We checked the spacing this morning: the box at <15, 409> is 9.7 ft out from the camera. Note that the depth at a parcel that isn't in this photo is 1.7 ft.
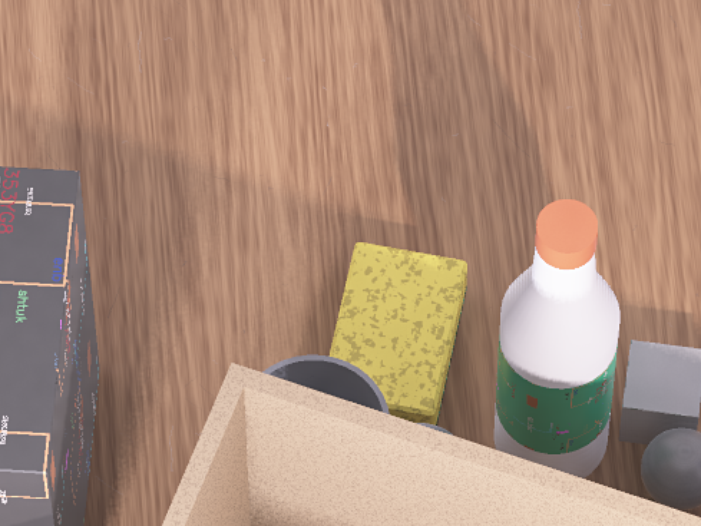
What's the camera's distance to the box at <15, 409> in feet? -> 9.7 ft
